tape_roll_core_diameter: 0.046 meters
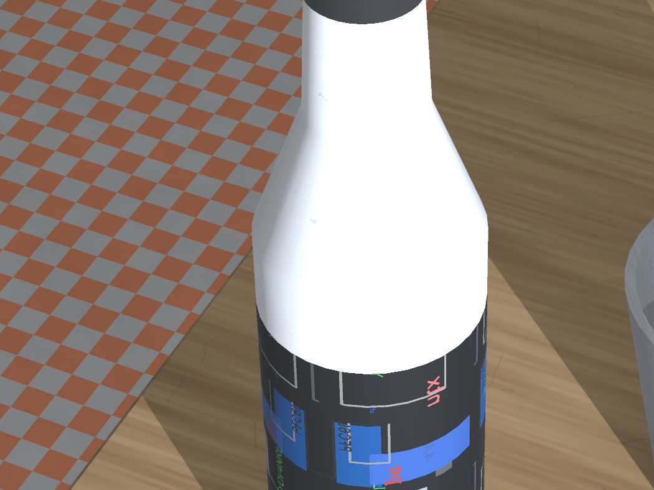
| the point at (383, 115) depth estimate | 0.61 meters |
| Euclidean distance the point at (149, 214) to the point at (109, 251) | 0.056 meters |
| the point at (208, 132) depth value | 2.316 meters |
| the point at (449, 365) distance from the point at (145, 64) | 1.757 meters |
